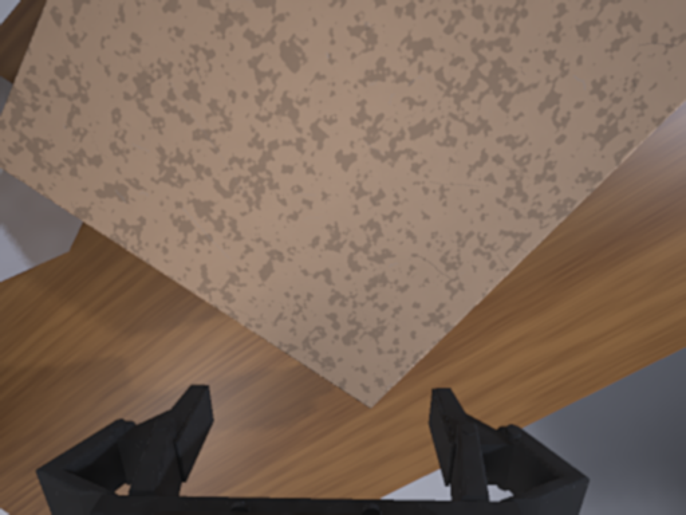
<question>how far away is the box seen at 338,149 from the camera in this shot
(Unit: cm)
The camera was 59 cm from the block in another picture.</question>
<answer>7.5</answer>
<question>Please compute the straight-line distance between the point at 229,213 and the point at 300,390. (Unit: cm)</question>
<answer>13.9</answer>
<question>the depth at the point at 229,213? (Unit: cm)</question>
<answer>8.1</answer>
